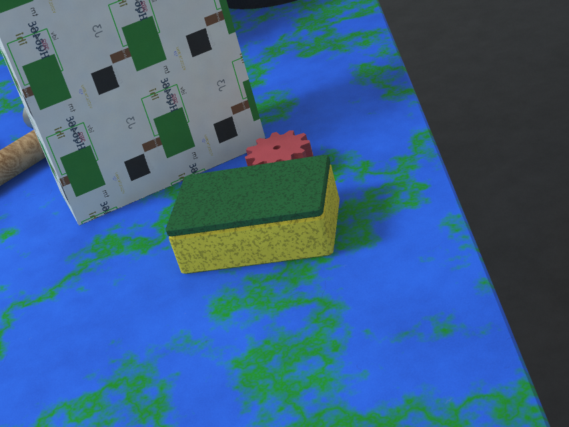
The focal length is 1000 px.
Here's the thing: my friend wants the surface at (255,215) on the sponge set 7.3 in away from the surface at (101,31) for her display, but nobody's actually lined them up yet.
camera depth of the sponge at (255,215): 24.1 in
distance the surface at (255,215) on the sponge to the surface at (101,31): 6.9 in
